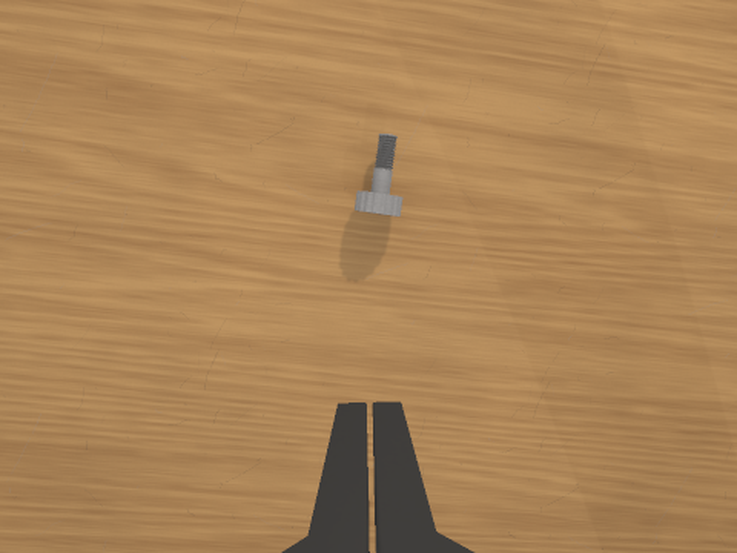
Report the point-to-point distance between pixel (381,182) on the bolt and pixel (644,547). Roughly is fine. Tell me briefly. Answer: 22cm
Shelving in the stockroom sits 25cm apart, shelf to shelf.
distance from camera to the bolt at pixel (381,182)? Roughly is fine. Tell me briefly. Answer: It's 21cm away.
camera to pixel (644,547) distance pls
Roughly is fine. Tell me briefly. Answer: It's about 25cm away.
